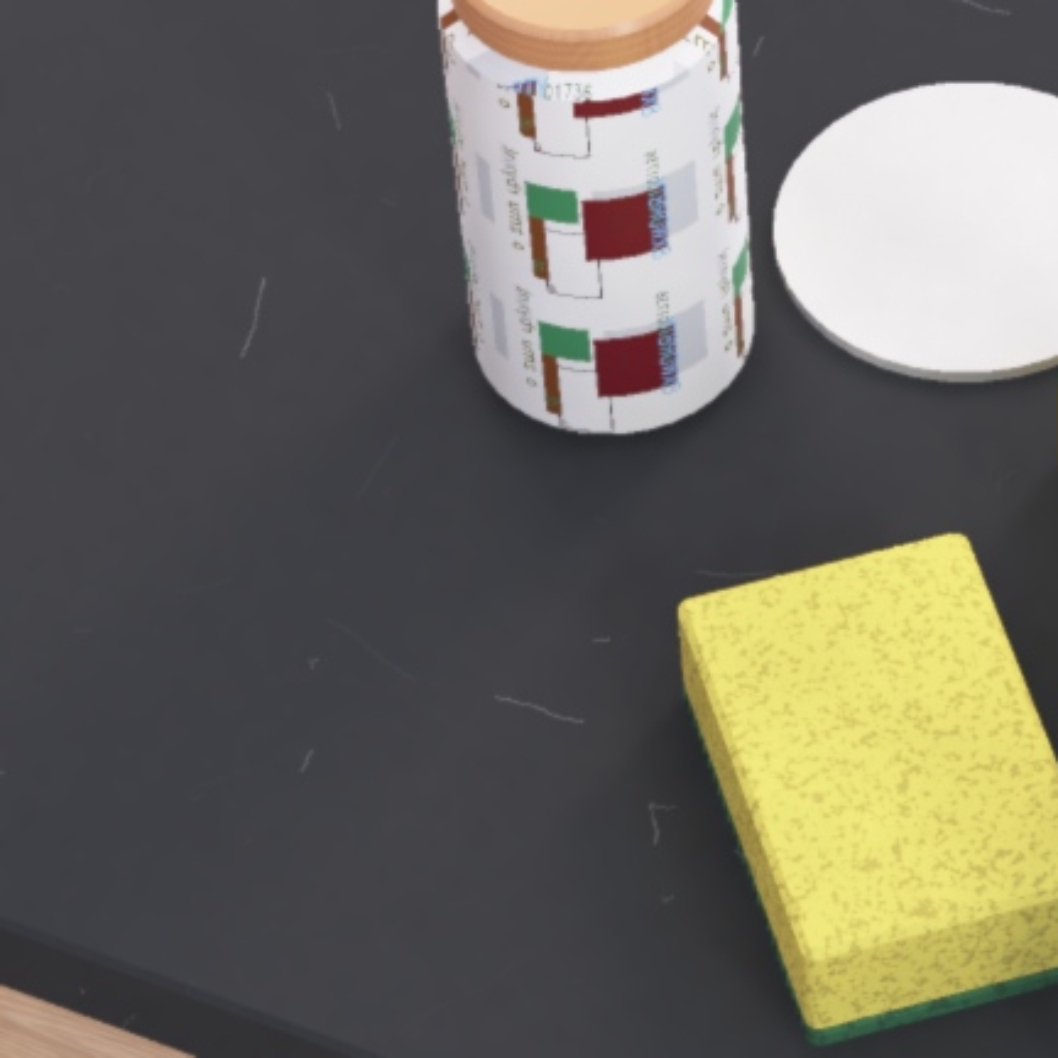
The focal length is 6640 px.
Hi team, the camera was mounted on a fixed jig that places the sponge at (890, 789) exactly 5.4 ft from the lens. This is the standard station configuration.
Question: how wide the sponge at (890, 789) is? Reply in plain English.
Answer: 0.3 ft wide.

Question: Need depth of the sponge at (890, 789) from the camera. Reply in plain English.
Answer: 5.4 ft from the camera.

